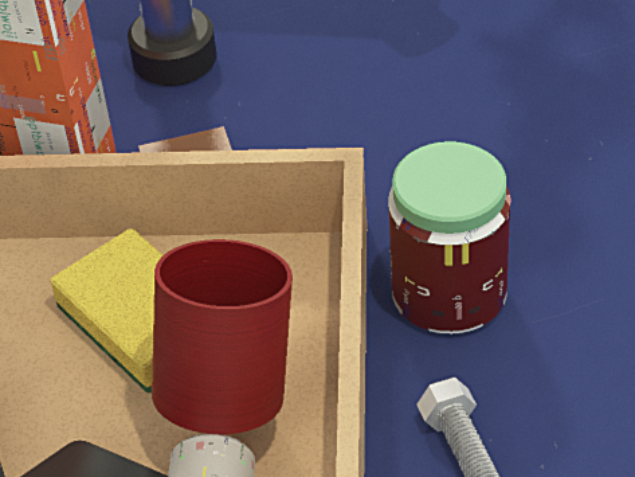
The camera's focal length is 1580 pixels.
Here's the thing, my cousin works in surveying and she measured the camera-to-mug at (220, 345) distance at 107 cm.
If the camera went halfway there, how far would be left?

53.5 cm.

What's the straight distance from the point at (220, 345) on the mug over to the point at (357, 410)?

About 10.4 cm.

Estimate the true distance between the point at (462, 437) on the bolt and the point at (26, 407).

About 33.4 cm.

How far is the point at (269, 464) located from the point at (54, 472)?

About 15.7 cm.

